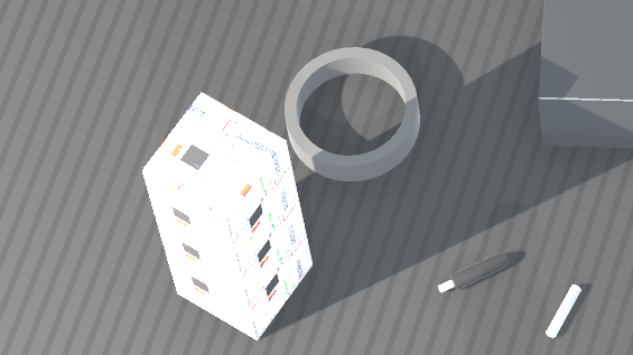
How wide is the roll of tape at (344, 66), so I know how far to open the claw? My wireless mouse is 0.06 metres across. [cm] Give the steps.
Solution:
Distance from the camera ≈ 291.5 cm
Edge pixels: (287, 127), (417, 101)
Size in the image = √((417 − 287)² + (127 − 101)²) = 133 px
Focal length ≈ 4210 px
Real size = distance from the camera × size in the image ÷ focal length = 291.5 × 133 ÷ 4210 = 9.2 cm
